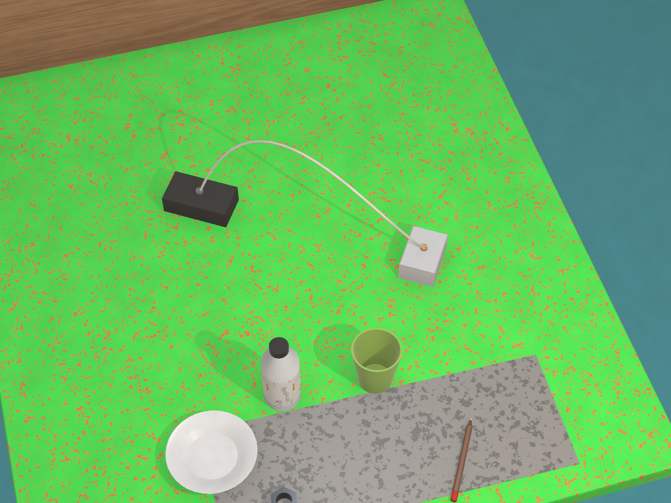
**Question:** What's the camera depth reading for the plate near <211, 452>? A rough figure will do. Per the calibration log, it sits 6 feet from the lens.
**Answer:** 6 feet

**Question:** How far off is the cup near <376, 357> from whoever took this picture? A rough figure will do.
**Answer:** 6 feet

